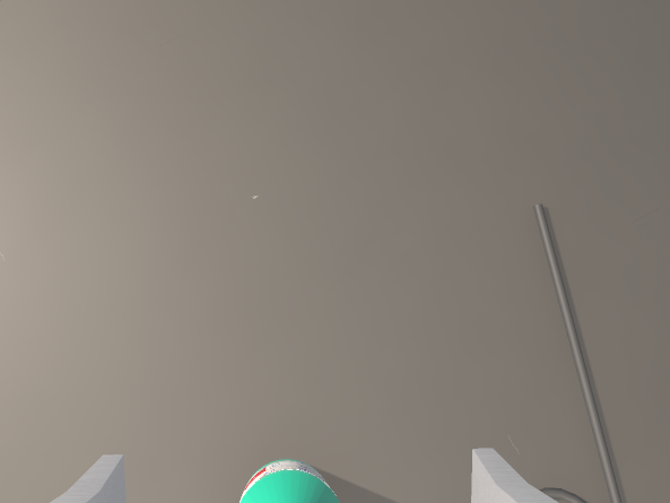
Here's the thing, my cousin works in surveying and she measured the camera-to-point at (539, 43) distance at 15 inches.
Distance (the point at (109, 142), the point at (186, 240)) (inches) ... 2.6
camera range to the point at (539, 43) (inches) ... 15
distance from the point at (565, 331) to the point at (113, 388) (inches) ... 8.9
